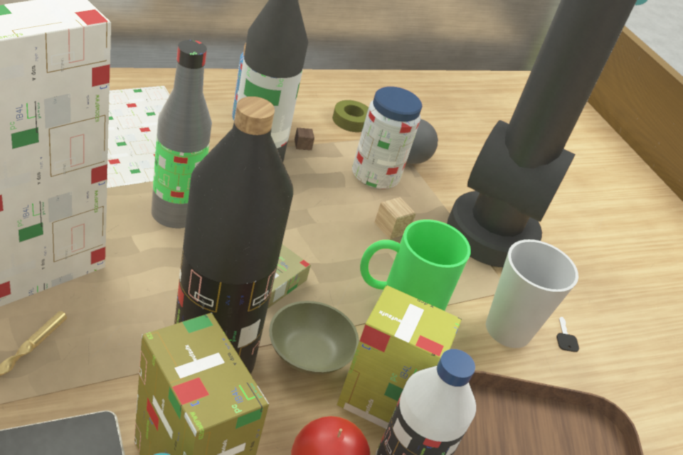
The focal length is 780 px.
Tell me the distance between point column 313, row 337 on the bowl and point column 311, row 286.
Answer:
0.08 m.
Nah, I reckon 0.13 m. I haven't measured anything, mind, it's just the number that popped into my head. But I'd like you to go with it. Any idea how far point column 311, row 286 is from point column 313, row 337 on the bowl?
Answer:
0.08 m.
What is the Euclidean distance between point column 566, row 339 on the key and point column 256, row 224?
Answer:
0.48 m.
